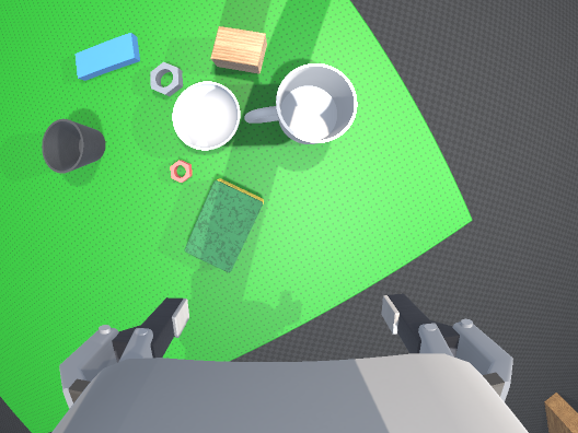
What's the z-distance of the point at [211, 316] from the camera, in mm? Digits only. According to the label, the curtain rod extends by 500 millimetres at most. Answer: 490
